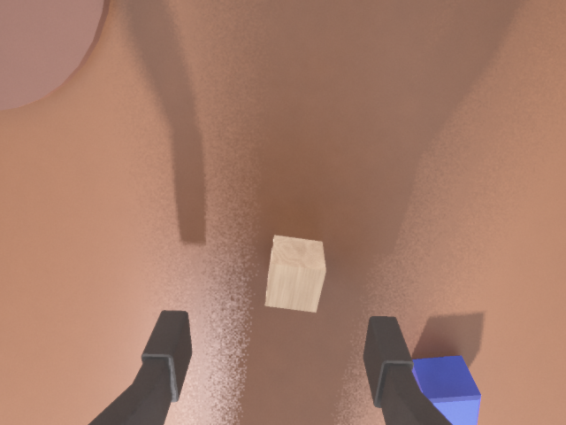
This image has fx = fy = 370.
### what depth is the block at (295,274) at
Roughly 129 mm.

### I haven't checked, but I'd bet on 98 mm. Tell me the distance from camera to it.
Close to 129 mm.

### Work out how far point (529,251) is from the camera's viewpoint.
It's 144 mm away.

